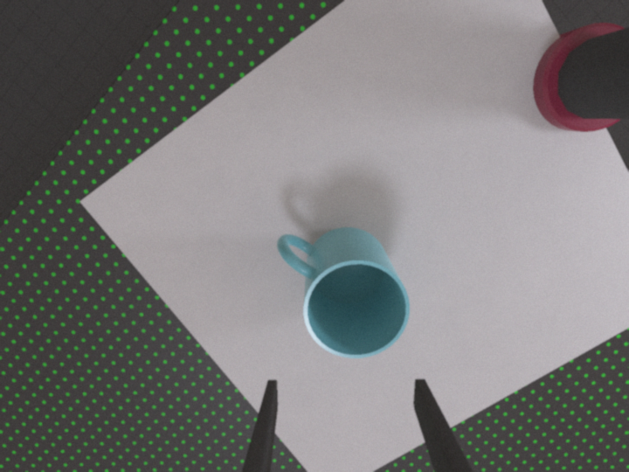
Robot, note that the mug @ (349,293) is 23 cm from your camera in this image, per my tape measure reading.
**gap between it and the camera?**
23 cm

